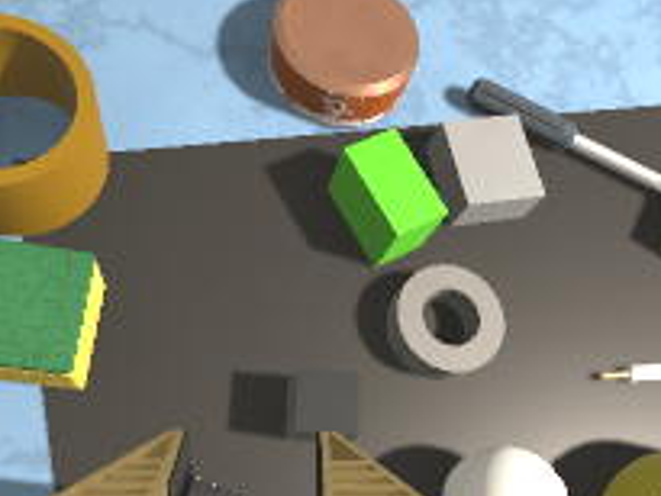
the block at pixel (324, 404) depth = 271 mm
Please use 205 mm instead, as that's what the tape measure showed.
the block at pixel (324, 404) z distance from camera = 205 mm
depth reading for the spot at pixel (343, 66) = 267 mm
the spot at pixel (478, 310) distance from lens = 245 mm
